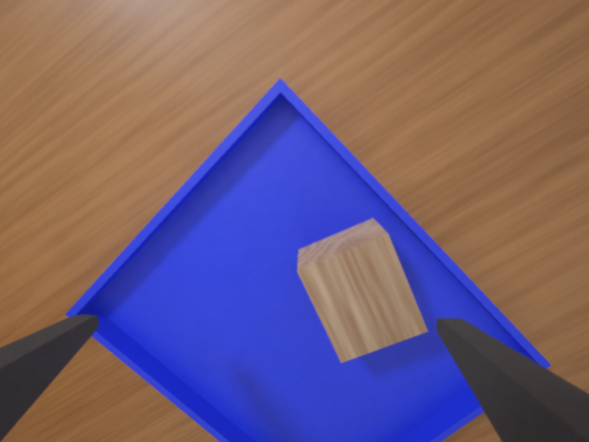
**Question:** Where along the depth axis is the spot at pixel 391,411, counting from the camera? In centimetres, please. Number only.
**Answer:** 17.1

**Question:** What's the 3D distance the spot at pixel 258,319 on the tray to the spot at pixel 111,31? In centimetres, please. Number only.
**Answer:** 14.3

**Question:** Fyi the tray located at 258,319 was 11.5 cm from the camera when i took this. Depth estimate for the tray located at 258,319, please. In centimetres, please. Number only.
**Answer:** 11.5

